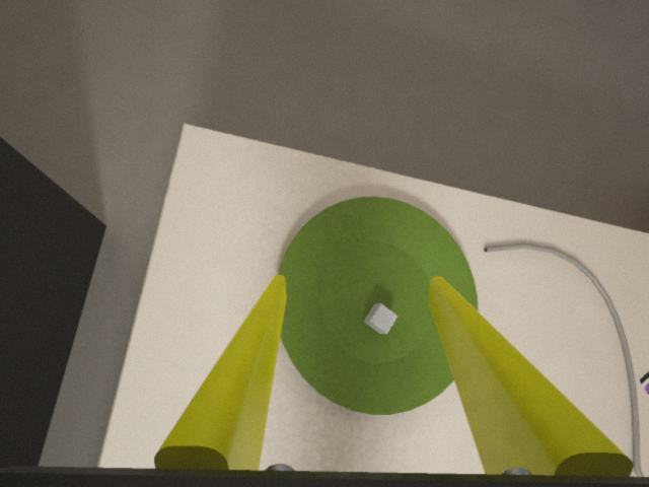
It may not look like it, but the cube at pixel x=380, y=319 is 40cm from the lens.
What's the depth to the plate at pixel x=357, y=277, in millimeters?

approx. 427 millimeters

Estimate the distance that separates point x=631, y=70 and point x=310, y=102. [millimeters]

approx. 1421 millimeters

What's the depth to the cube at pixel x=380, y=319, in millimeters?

400 millimeters

